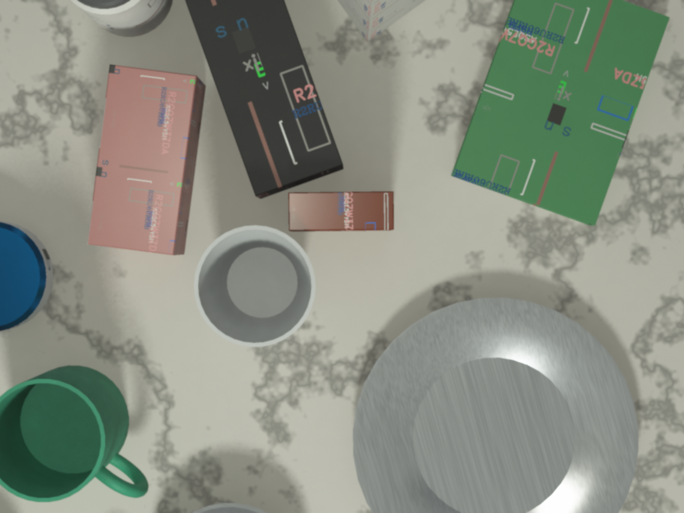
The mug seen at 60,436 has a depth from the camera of 115 cm.
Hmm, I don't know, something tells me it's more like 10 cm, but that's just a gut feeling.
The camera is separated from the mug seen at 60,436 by 115 cm.
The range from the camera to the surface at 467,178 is 113 cm.
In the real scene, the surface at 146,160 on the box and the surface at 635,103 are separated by 38 cm, point to point.
